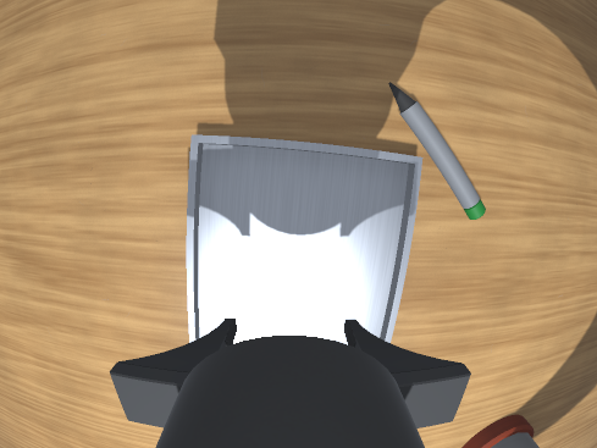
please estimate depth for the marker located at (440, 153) 15.3 cm
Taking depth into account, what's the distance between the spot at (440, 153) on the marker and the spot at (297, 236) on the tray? 9 cm
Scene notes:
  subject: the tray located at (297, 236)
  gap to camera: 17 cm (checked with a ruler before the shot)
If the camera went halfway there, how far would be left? 8.5 cm
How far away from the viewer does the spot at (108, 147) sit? 15.9 cm
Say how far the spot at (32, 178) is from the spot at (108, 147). 7.3 cm
